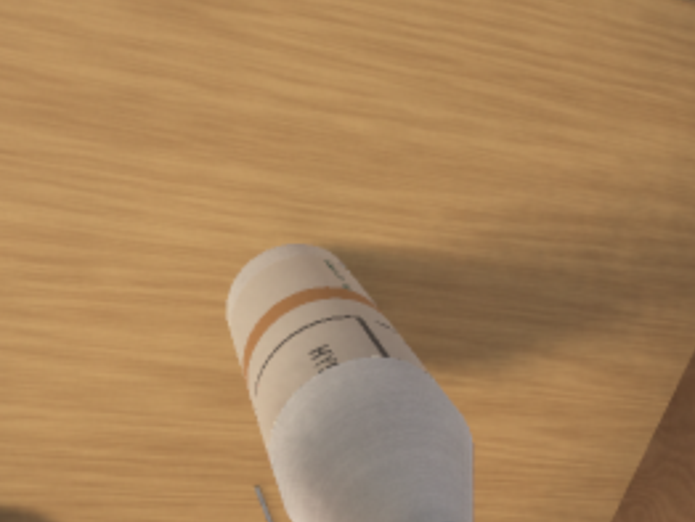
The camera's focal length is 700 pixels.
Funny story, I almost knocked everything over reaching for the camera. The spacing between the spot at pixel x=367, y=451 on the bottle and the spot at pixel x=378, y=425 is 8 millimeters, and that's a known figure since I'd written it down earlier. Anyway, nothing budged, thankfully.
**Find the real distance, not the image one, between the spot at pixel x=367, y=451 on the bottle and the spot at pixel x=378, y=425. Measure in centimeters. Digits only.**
0.8

